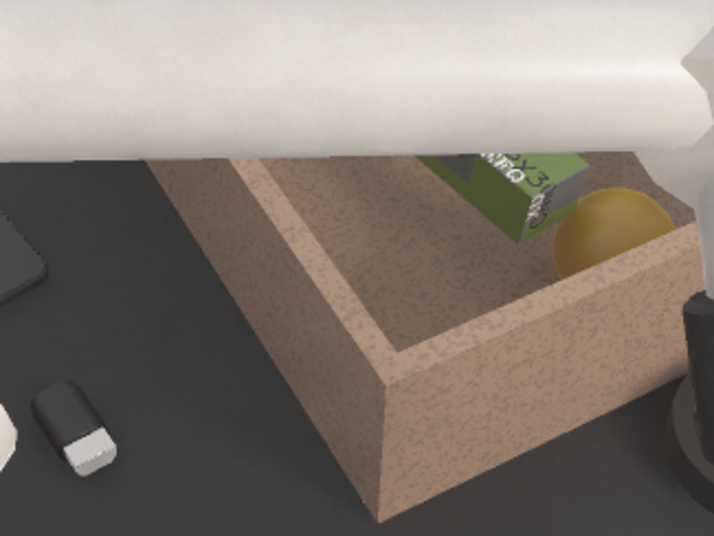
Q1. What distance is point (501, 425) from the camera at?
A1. 74.6 centimeters

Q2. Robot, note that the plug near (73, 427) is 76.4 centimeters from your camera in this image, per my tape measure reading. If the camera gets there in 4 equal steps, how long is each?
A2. 19.1 centimeters

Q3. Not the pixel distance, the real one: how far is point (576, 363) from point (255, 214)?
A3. 17.8 centimeters

